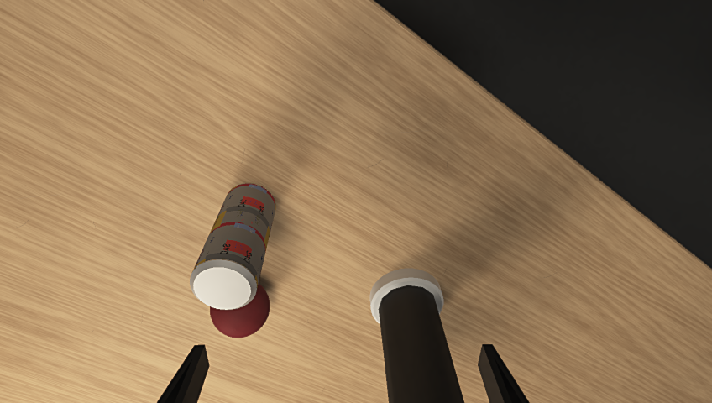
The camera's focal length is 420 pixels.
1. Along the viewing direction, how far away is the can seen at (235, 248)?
Roughly 33.8 centimetres.
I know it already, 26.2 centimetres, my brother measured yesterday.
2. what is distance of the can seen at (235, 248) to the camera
26.2 centimetres.
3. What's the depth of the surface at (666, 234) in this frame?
Roughly 38.3 centimetres.
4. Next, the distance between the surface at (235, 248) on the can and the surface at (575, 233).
Roughly 29.8 centimetres.
